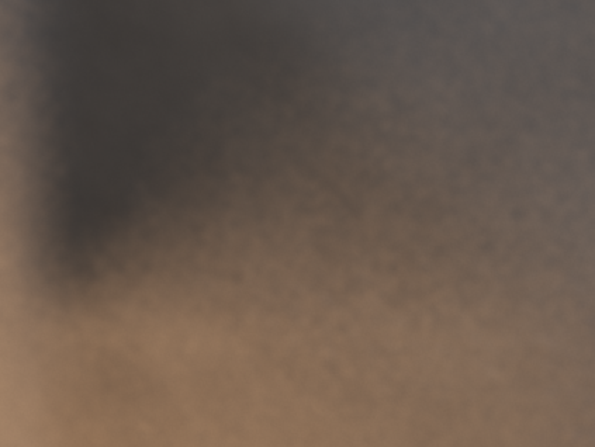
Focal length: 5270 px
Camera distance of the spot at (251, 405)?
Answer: Close to 6.9 ft.
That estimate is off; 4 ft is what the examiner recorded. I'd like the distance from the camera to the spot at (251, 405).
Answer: The depth is 4 ft.
